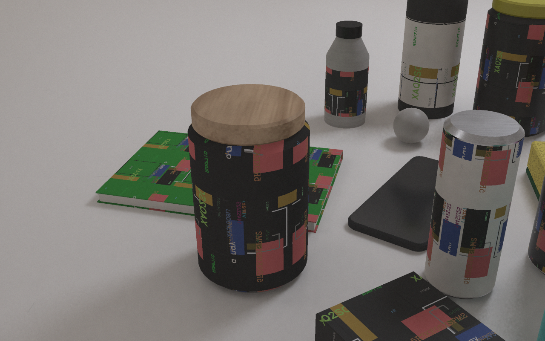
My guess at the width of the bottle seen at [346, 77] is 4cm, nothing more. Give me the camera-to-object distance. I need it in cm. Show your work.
Physical size ≈ 4.8 cm
Opposite edges: (325, 73), (368, 75)
Apparent size = √((368 - 325)² + (75 - 73)²) = 43 px
Focal length ≈ 620 px
Depth = focal length · physical size / apparent size = 620 · 4.8 / 43 = 69.2 cm
